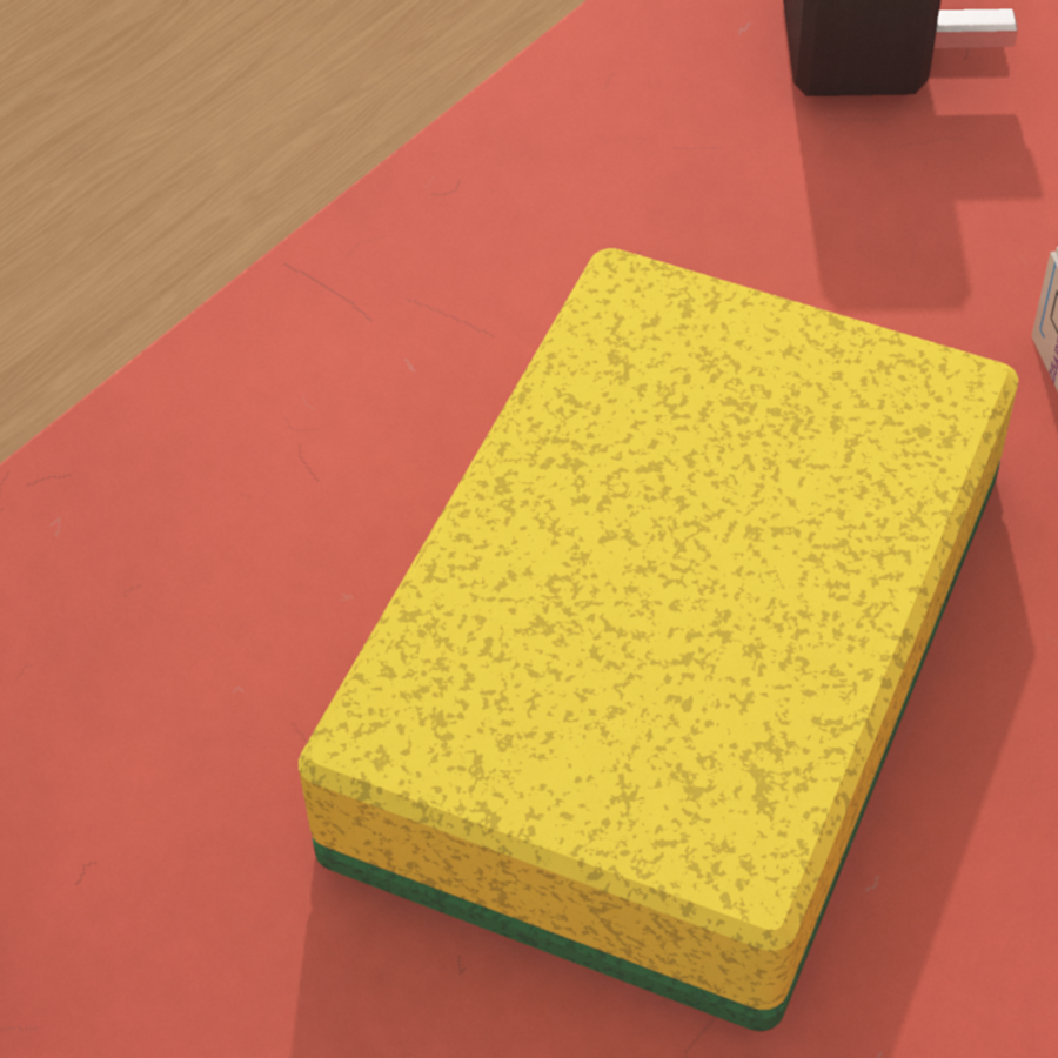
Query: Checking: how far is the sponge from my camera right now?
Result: 0.332 meters
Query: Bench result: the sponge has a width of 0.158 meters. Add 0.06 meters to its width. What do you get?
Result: 0.218 meters
